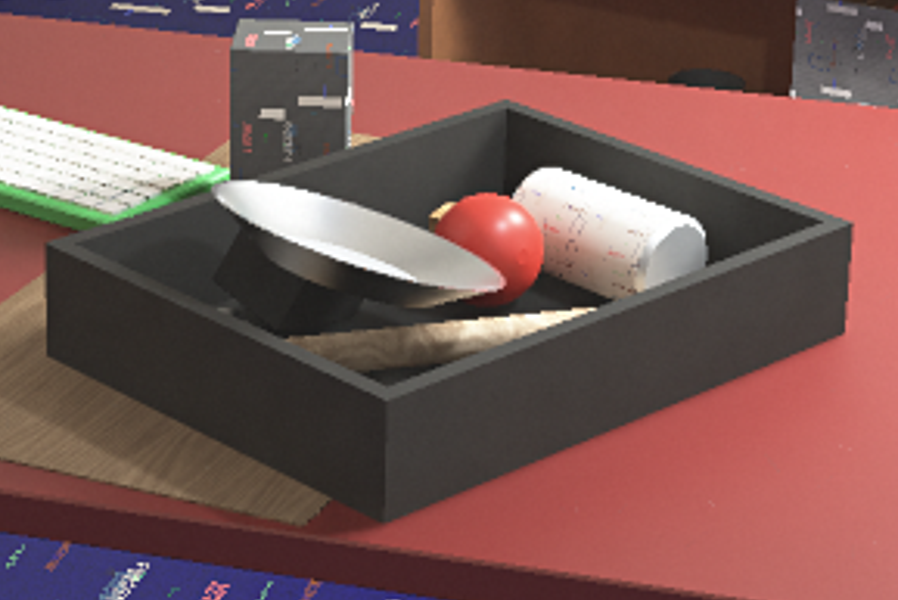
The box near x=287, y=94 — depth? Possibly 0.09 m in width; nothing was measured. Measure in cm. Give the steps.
Actual span: about 7.8 cm
Edge pixels: (231, 99), (349, 99)
Span in the image = 349 - 231 = 118 px
Focal length: about 3240 px
Depth = focal length * actual span / span in the image = 3240 * 7.8 / 118 = 214.2 cm
